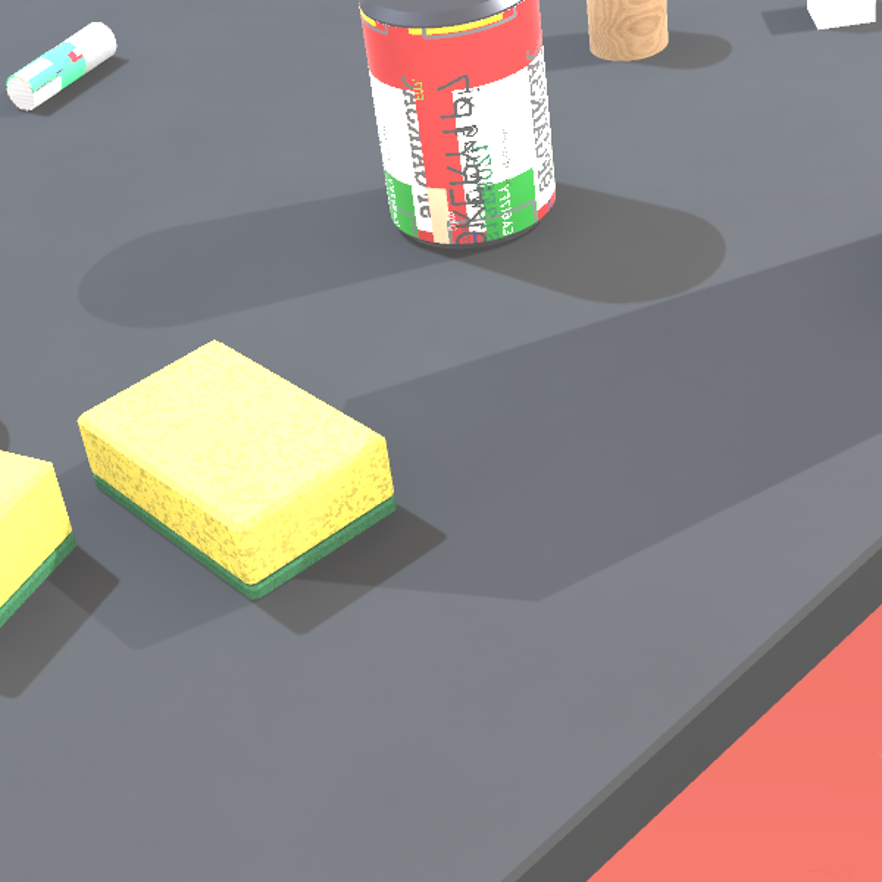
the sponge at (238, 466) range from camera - 62 cm
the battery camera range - 97 cm
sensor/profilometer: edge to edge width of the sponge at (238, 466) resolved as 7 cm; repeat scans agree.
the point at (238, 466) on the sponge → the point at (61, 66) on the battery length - 41 cm
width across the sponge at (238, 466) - 7 cm
